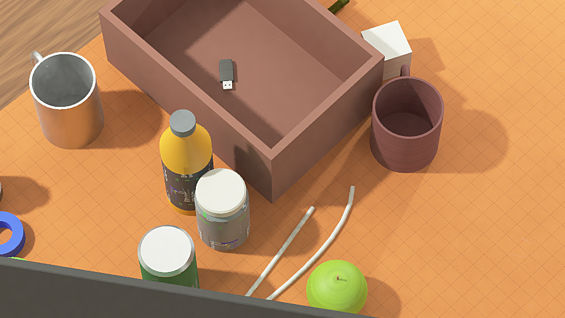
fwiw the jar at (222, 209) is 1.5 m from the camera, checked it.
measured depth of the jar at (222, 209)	1.5 m
